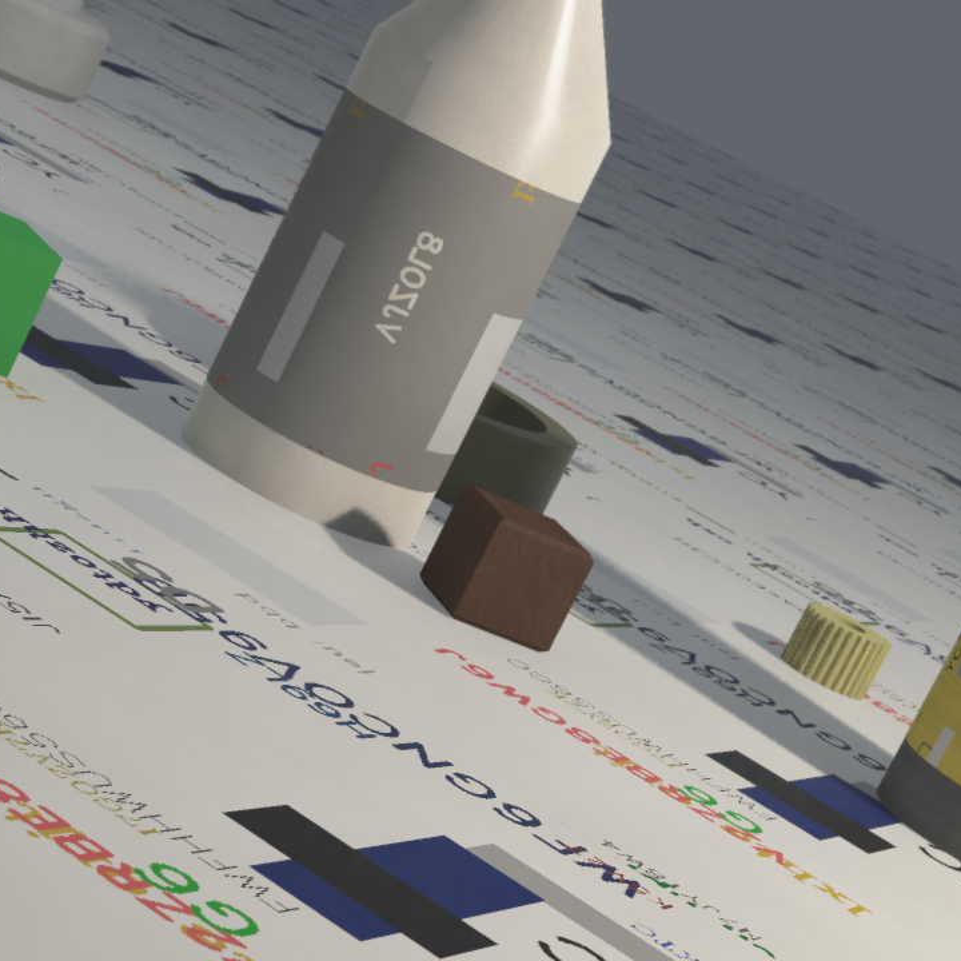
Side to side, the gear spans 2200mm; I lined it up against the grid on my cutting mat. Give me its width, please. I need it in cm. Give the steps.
2200mm can't be right, so I'll go by the picture.
Depth ~ 81.2 cm
Edge pixels: (794, 629), (875, 672)
Apparent size = sqrt((875 - 794)**2 + (672 - 629)**2) = 92 px
Focal length ~ 3010 px
True size = depth * apparent size / focal length = 81.2 * 92 / 3010 = 2.5 cm
